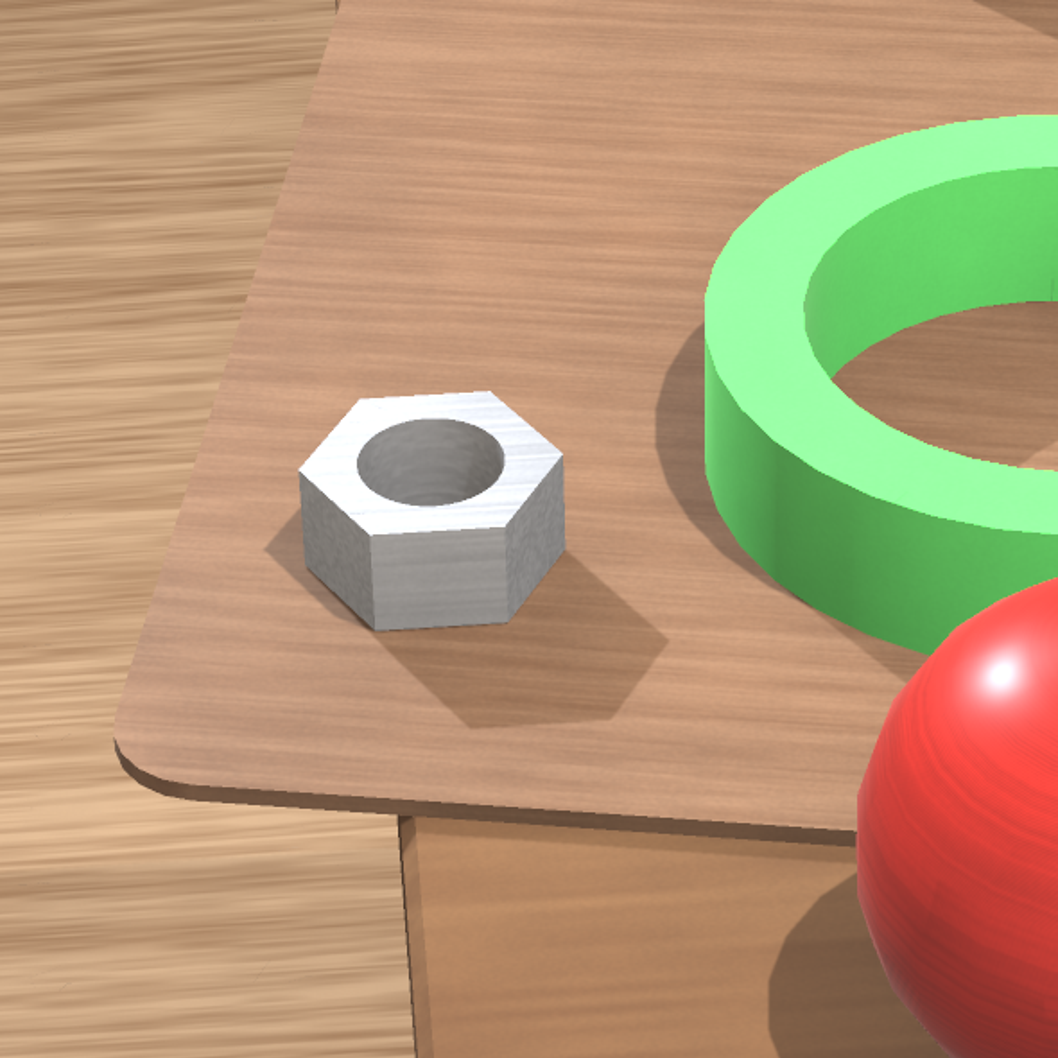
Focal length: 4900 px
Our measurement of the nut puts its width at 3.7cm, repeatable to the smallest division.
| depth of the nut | 67.8cm |
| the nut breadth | 3.7cm |
